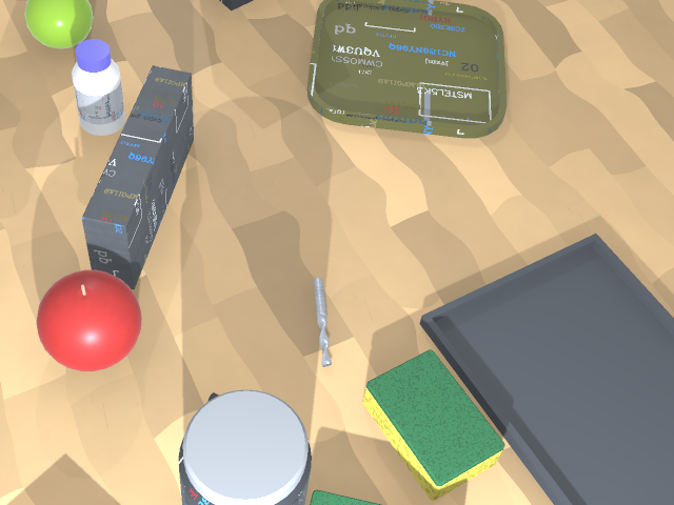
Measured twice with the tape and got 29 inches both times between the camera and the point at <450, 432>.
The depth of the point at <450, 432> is 29 inches.
